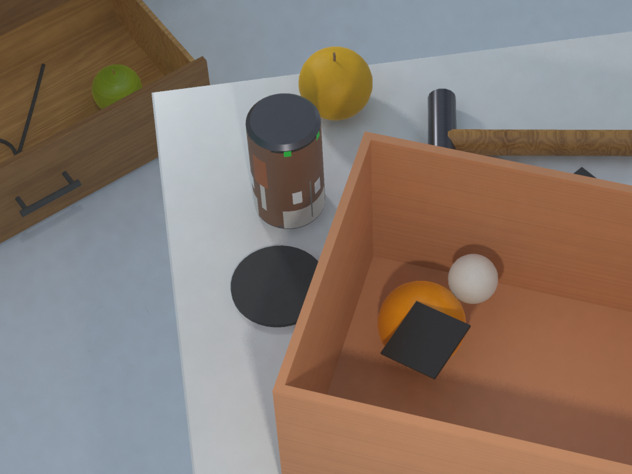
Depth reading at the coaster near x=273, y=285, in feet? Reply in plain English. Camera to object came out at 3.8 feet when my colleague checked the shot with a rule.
The range from the camera to the coaster near x=273, y=285 is 3.8 feet.
